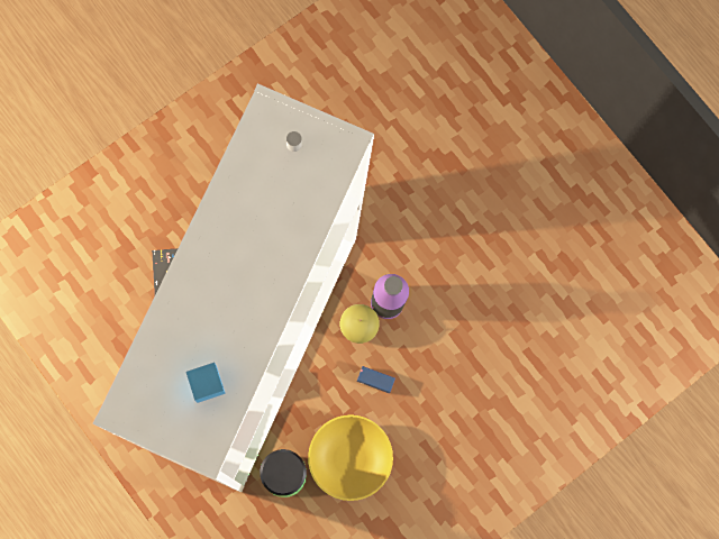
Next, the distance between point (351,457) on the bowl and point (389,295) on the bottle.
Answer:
1 foot
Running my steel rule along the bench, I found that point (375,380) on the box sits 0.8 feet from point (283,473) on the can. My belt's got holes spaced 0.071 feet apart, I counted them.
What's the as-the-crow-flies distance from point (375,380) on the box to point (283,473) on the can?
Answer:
0.8 feet
